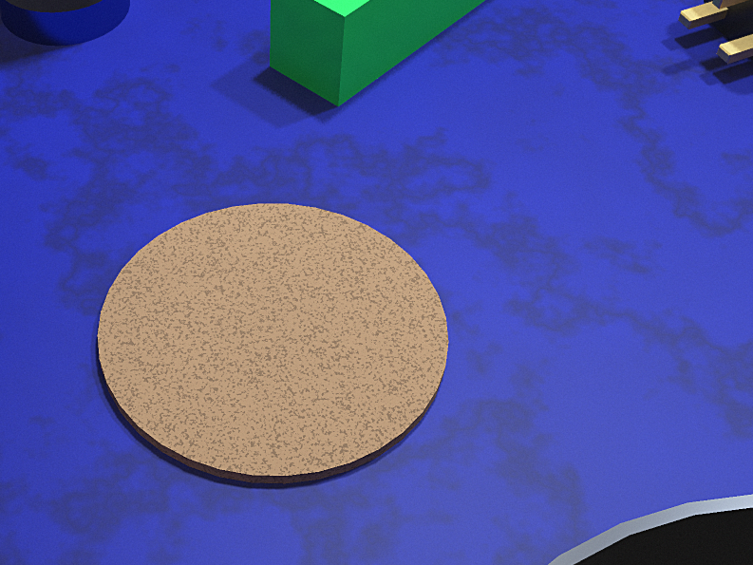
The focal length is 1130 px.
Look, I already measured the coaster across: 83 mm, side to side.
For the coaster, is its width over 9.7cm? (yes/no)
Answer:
no
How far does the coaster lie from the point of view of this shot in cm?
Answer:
26.9cm
